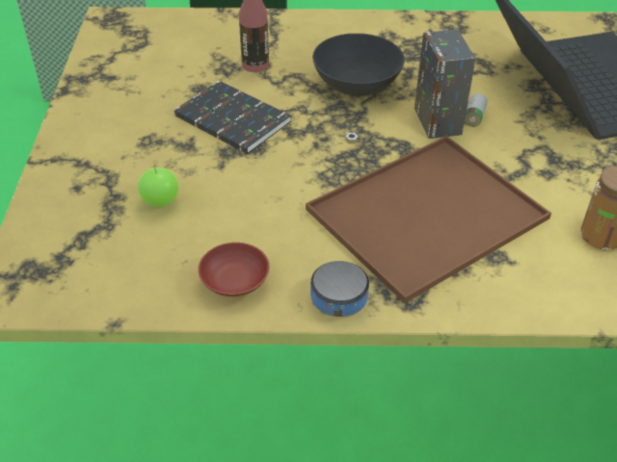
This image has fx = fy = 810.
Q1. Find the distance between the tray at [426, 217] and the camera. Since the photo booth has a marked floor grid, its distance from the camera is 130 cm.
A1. The range from the camera to the tray at [426, 217] is 130 cm.

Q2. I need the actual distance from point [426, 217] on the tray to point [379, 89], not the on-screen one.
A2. A string stretched from point [426, 217] on the tray to point [379, 89] would measure 32 cm.

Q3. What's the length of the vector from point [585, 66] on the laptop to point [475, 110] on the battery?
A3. Going straight from point [585, 66] on the laptop to point [475, 110] on the battery covers 30.1 cm.

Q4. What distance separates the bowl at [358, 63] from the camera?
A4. In camera coordinates, the bowl at [358, 63] has a depth of 160.2 cm.

